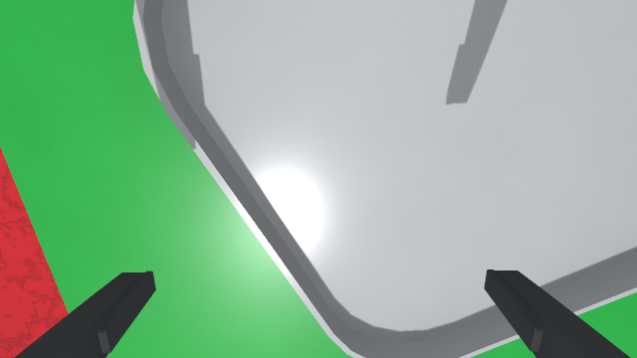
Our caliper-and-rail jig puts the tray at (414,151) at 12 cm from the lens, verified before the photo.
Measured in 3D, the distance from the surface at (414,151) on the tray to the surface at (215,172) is 6.6 cm.
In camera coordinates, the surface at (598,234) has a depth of 13.7 cm.
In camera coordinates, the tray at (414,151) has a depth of 12 cm.
